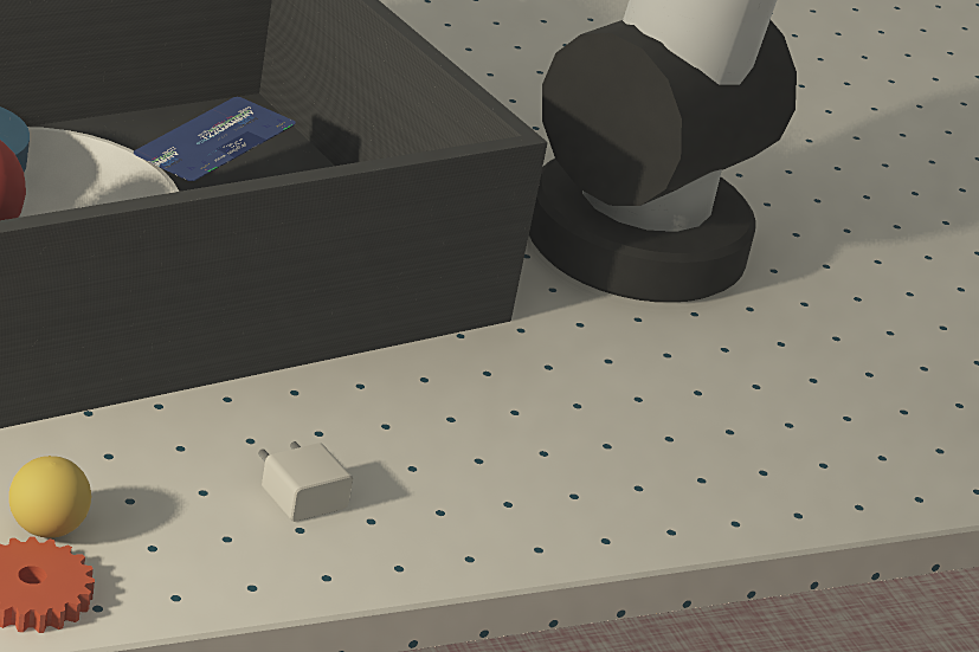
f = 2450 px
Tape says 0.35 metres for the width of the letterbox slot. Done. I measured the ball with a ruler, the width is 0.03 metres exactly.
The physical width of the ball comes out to 0.03 metres.
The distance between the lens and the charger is 0.95 metres.
